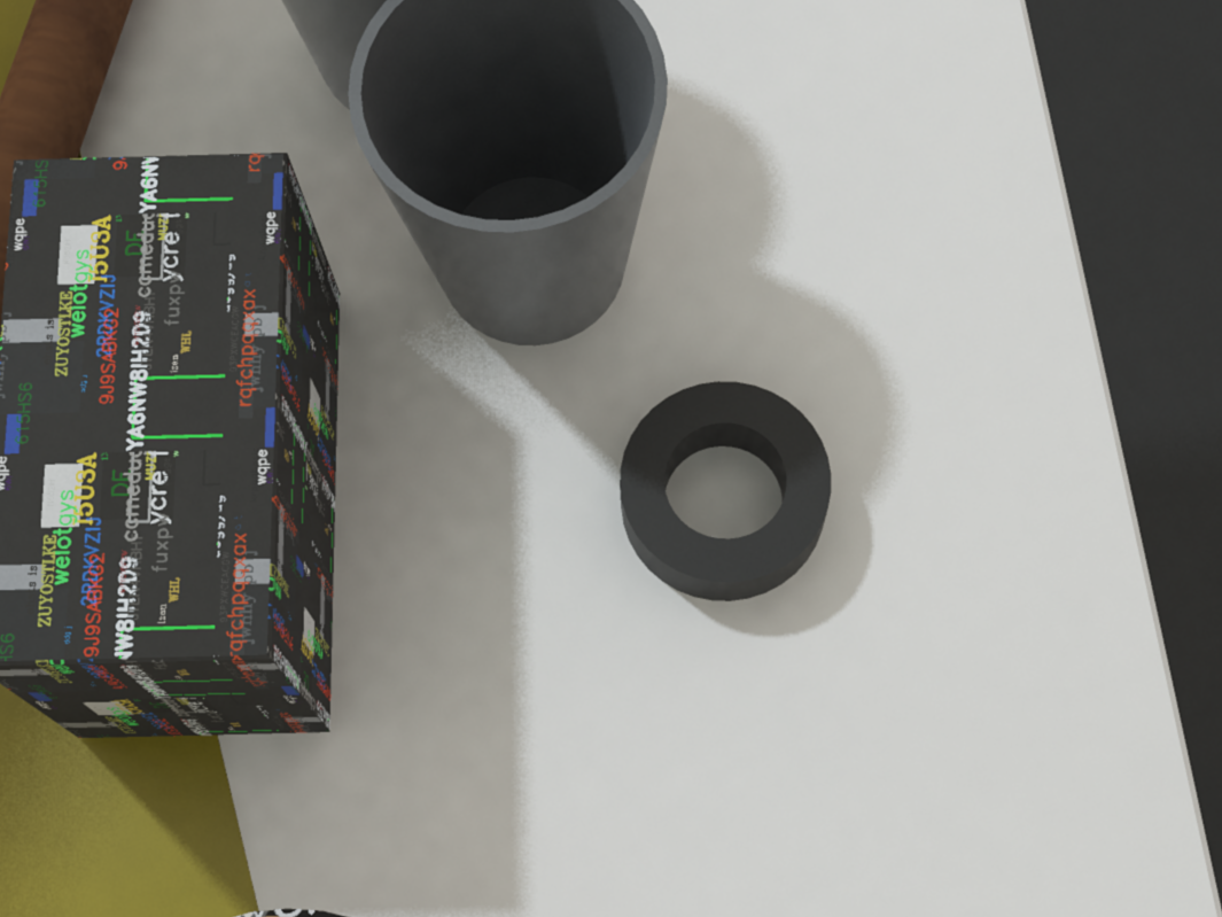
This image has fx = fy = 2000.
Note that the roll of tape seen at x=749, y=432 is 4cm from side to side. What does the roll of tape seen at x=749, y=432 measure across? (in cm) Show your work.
Physical size: about 4.0 cm (given)
No estimate is needed, so the answer is 4.0 cm.
